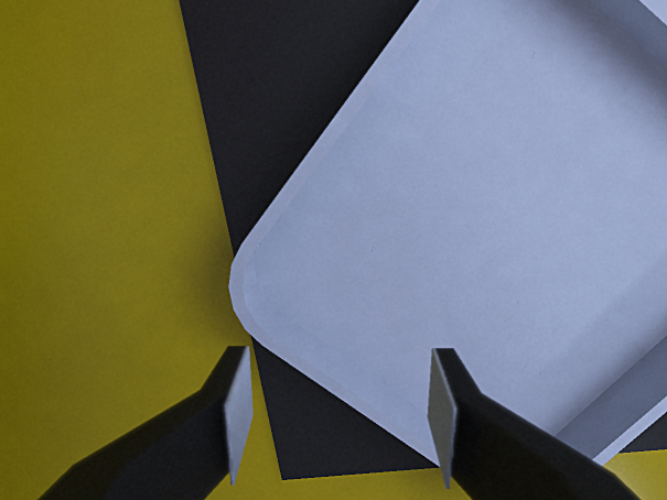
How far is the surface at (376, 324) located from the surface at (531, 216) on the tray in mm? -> 97 millimeters
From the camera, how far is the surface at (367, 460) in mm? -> 306 millimeters
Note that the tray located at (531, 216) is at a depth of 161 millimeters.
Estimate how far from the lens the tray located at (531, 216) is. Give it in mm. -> 161 millimeters
